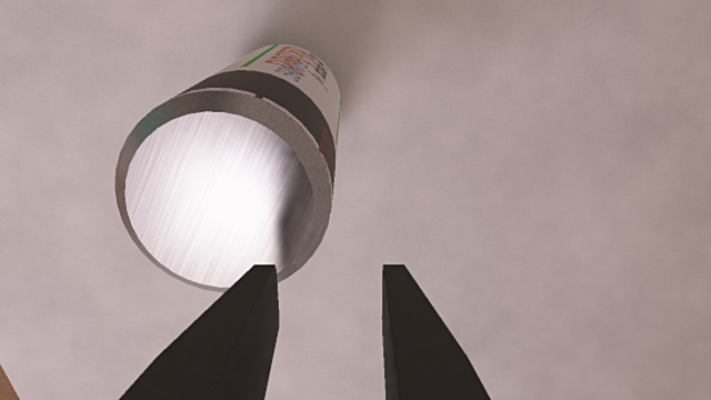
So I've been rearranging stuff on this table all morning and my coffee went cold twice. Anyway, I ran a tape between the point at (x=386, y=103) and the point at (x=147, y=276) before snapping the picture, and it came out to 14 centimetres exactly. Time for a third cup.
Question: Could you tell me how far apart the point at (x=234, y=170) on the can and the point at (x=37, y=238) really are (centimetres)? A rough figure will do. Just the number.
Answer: 19

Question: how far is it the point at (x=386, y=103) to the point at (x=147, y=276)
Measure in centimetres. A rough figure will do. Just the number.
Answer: 14

